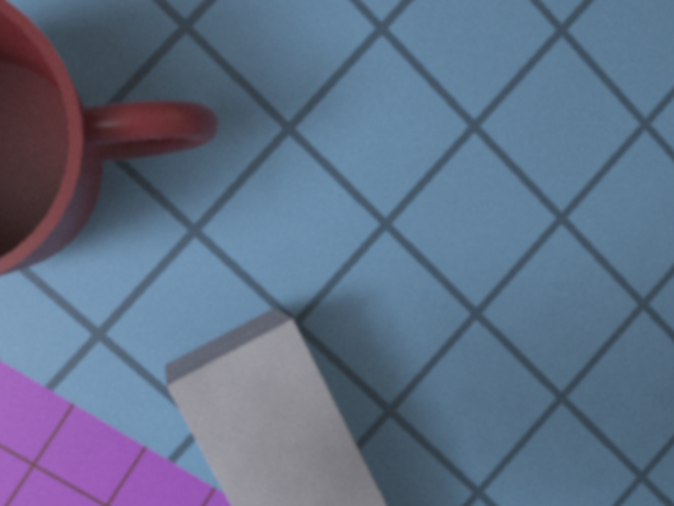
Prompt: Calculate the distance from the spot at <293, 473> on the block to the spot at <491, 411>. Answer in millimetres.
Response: 96 mm

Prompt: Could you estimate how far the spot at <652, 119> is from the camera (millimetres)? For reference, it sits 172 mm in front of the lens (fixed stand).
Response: 172 mm

